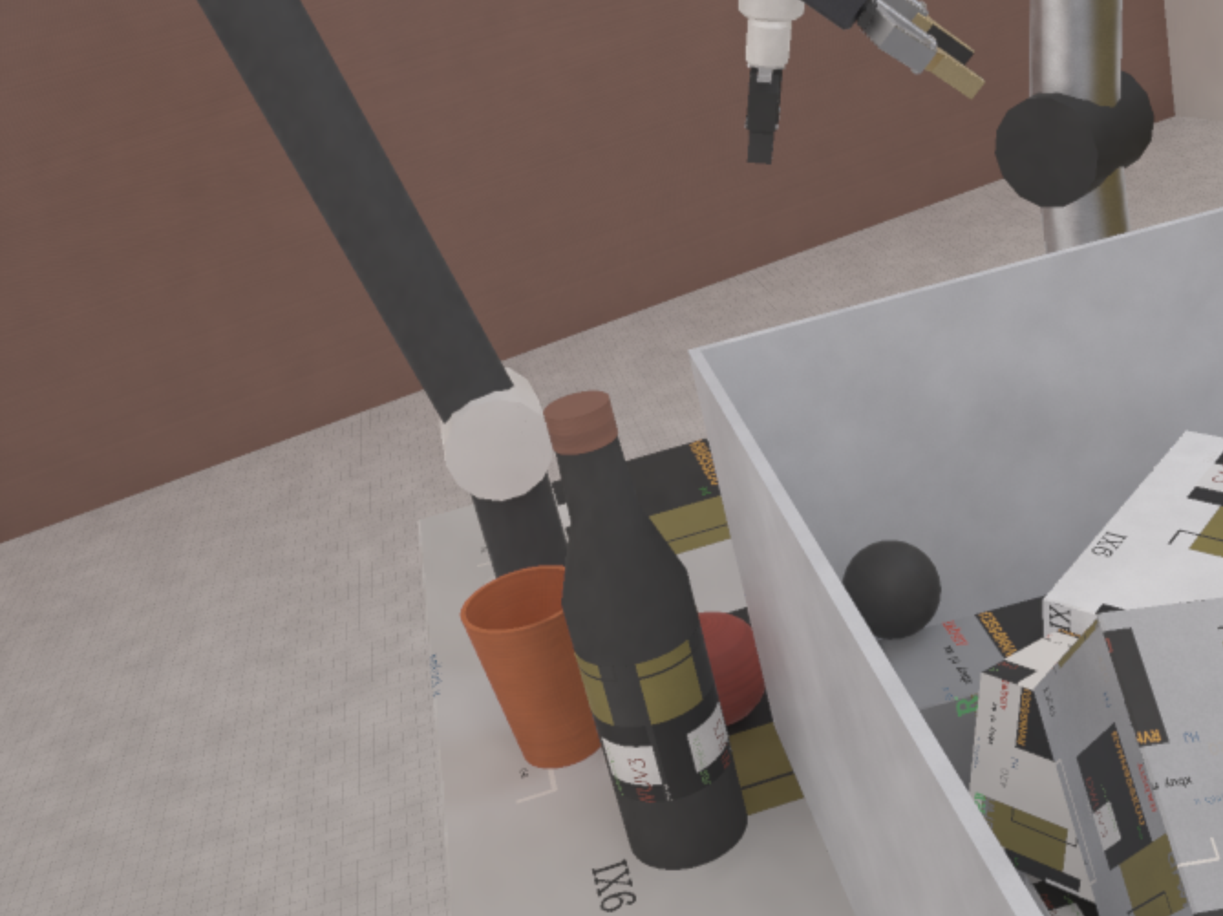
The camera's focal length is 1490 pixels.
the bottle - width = 58 millimetres.
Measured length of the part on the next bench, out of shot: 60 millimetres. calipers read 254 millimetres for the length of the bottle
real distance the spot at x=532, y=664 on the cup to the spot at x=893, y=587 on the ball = 219 millimetres.
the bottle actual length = 254 millimetres.
